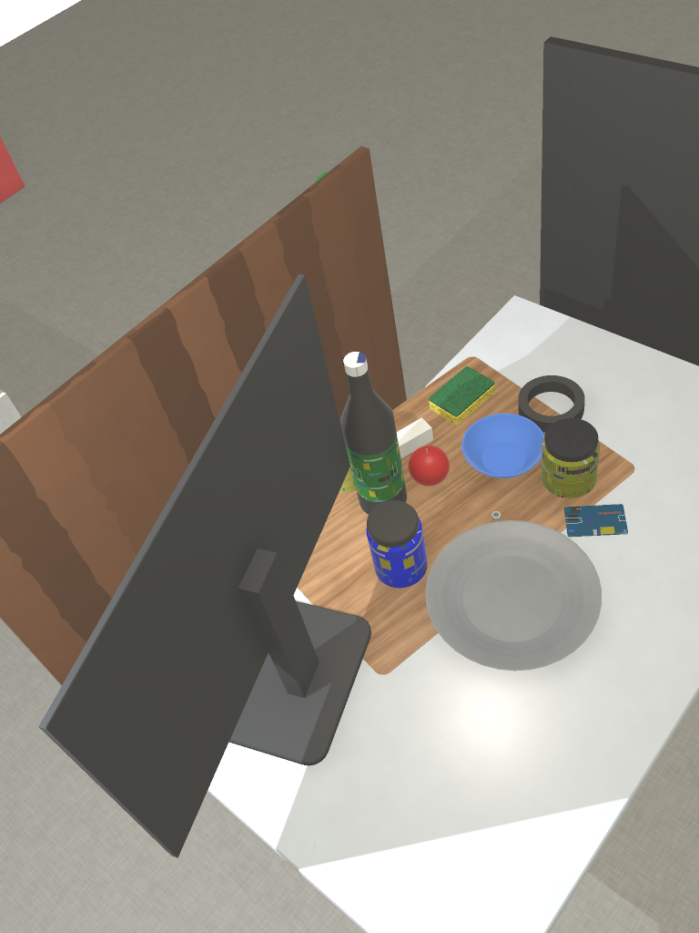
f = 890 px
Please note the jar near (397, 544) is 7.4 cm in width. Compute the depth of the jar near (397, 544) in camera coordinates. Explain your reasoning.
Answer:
True span ~ 7.4 cm (your figure)
Edge pixels: (371, 550), (423, 538)
Apparent span = sqrt((423 - 371)**2 + (550 - 538)**2) = 53 px
Distance from the camera = focal length * true span / apparent span = 890 * 7.4 / 53 = 124.3 cm
